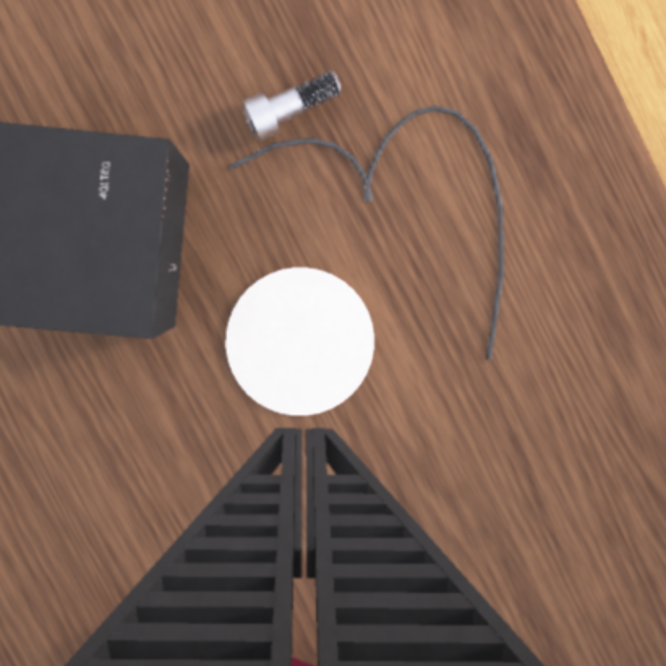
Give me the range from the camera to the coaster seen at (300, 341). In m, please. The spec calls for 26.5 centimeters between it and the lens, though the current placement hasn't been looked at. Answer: 0.346 m.
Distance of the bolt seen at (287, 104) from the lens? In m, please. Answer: 0.314 m.
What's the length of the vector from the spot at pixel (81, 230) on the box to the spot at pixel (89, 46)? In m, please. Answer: 0.134 m.
